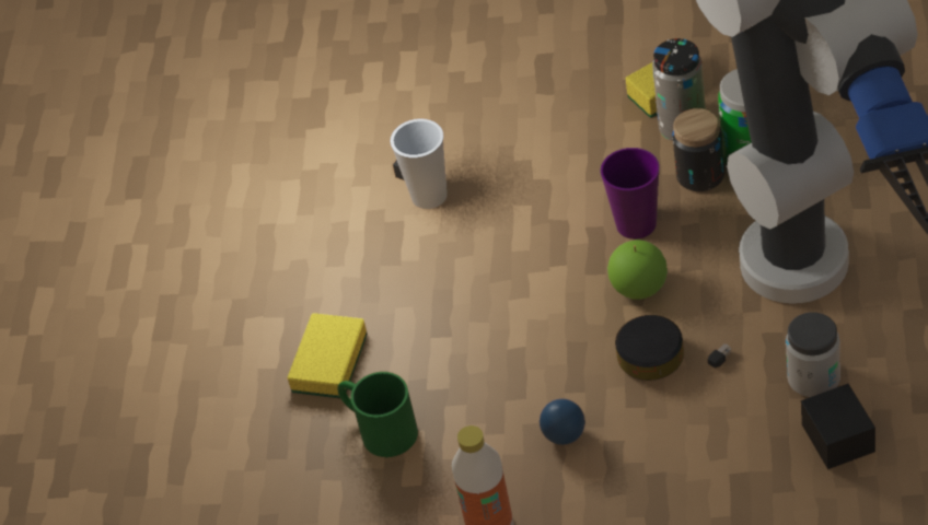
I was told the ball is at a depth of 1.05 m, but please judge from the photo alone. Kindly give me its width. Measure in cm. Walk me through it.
Distance from the camera ≈ 278.8 cm
Opposite edges: (540, 421), (584, 421)
Apparent size = 584 − 540 = 44 px
Focal length ≈ 2280 px
True size = distance from the camera × apparent size / focal length = 278.8 × 44 / 2280 = 5.4 cm
